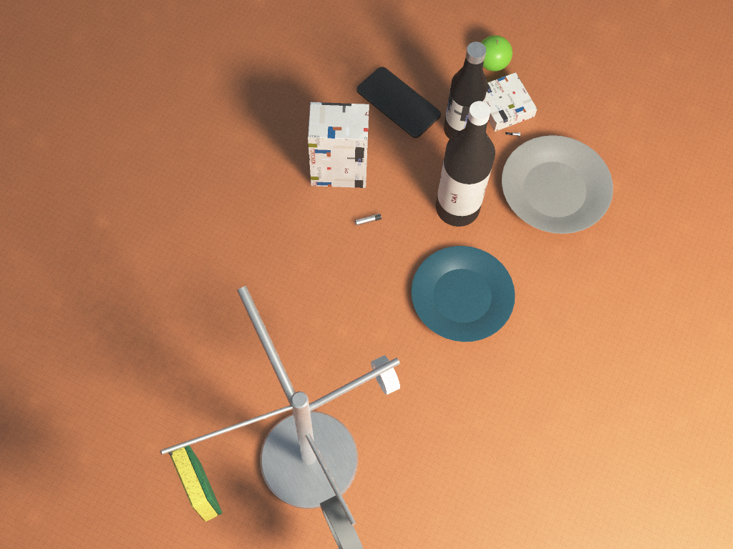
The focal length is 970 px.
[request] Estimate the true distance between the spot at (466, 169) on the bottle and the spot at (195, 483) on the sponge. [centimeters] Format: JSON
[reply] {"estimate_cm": 64}
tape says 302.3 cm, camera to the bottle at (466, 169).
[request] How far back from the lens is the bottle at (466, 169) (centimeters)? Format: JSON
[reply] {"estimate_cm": 302.3}
